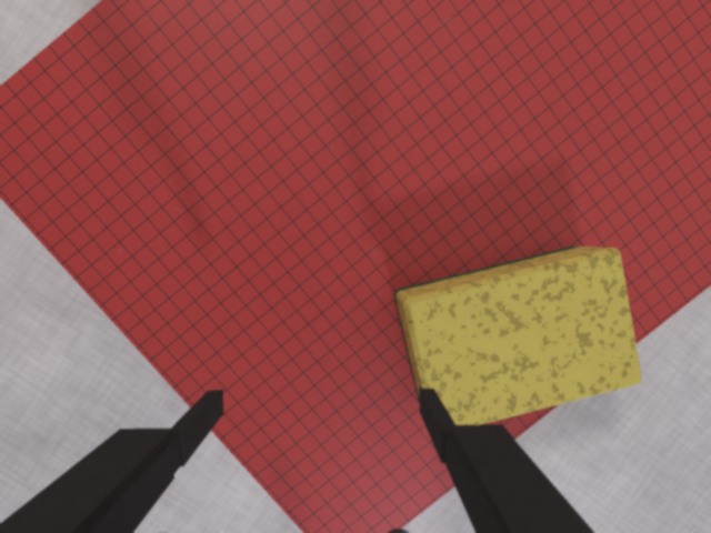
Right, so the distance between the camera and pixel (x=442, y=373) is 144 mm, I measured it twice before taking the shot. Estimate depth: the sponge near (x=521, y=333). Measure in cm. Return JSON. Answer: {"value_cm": 14.4}
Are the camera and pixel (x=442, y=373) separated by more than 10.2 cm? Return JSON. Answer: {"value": true}
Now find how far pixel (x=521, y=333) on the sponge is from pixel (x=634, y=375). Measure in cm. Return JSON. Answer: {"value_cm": 5.1}
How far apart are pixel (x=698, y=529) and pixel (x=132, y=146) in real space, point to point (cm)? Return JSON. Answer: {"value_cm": 33.6}
